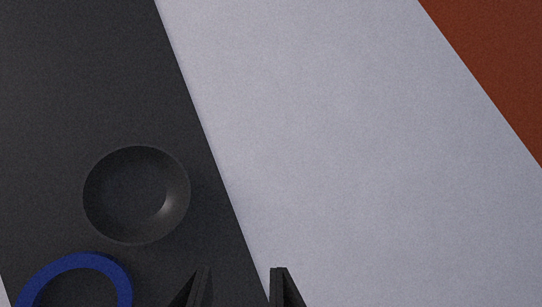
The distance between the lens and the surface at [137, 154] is 346 millimetres.
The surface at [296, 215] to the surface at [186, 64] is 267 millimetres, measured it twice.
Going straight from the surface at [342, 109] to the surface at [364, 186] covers 132 millimetres.
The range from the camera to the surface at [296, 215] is 424 millimetres.
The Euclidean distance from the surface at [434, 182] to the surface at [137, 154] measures 493 millimetres.
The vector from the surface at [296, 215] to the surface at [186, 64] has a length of 267 millimetres.
